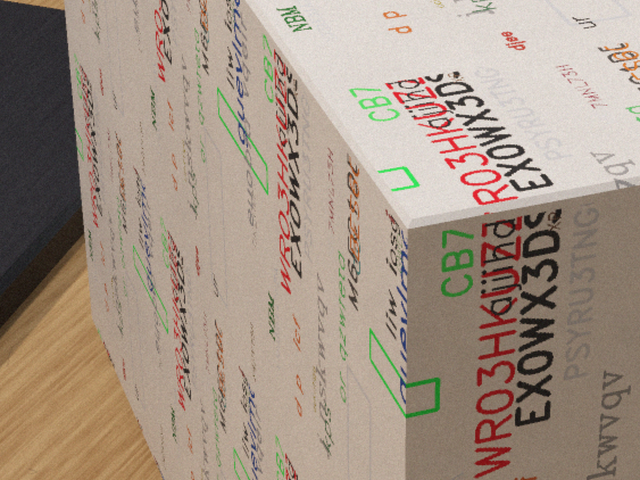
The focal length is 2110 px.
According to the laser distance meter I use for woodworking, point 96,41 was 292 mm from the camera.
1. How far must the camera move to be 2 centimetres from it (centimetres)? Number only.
27.2
